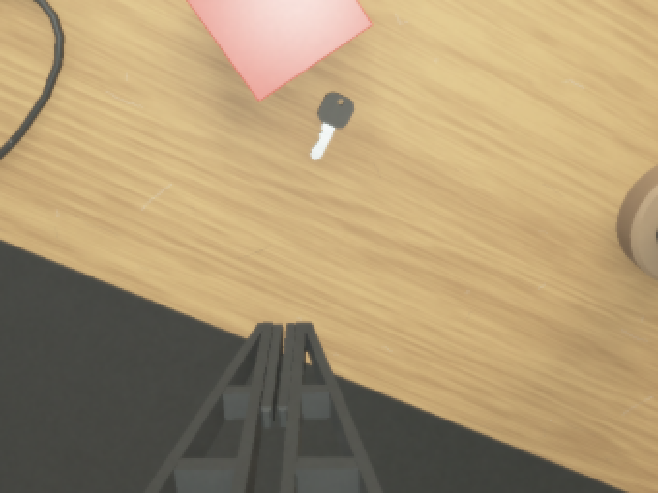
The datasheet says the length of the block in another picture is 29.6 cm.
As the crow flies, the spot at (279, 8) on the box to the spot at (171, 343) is 111.7 cm.
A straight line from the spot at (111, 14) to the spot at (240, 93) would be 8.9 cm long.
